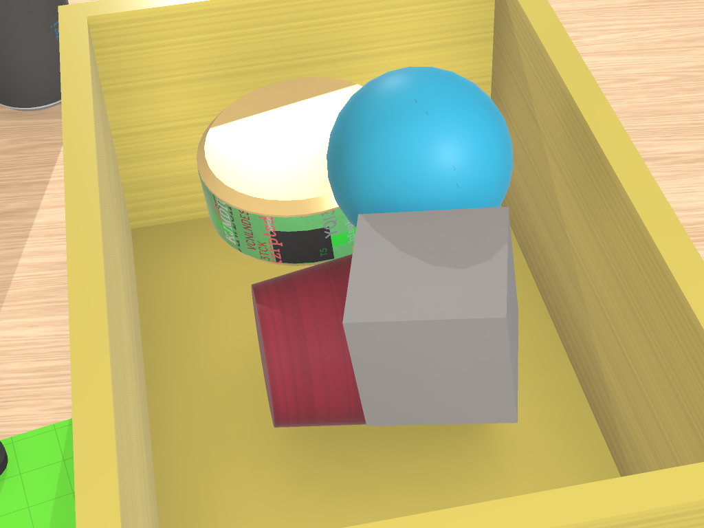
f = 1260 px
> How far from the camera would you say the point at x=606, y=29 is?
28.6 inches
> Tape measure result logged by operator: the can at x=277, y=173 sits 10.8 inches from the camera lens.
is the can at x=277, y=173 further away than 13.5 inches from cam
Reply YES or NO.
NO
